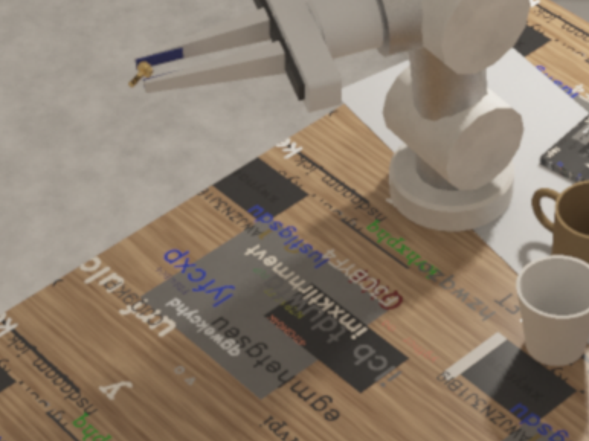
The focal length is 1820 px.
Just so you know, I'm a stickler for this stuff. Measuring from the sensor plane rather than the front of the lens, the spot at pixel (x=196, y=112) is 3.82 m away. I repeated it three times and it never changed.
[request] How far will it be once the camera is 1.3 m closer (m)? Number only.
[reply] 2.52
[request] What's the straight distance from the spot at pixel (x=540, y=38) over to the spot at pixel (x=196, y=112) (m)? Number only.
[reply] 1.53
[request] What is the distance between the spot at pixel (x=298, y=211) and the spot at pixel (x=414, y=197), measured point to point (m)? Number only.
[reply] 0.15
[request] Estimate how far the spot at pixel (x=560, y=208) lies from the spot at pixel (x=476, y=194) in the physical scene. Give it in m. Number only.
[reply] 0.11
